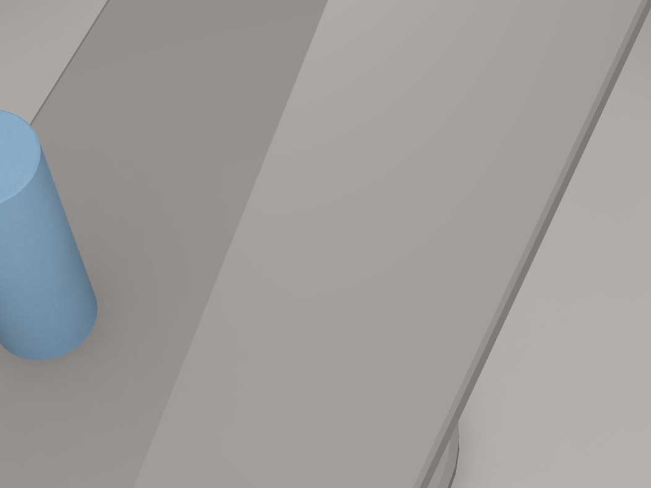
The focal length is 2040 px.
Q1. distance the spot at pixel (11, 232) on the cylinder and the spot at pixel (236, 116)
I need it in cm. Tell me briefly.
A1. The distance is about 8.2 cm.

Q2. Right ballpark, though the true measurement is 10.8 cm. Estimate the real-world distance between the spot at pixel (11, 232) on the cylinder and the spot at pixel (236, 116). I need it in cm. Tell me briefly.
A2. According to the information above, 10.8 cm.

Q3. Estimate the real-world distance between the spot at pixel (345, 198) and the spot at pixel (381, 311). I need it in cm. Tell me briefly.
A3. Straight line: 3.8 cm.

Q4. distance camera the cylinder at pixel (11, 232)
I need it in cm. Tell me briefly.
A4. The depth is 49.1 cm.

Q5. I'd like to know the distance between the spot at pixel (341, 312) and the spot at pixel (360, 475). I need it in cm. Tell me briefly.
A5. It comes to 4.8 cm.

